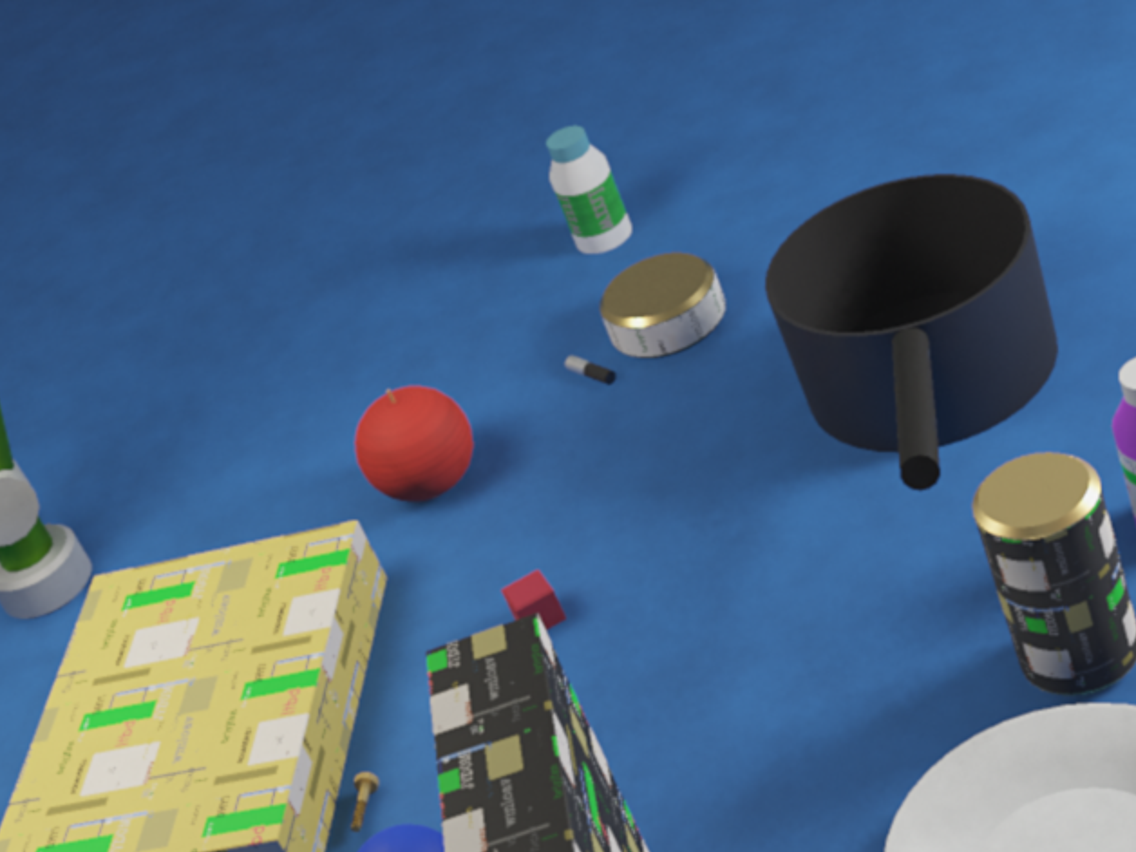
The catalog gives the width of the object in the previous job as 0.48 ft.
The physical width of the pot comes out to 0.5 ft.
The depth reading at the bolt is 4.5 ft.
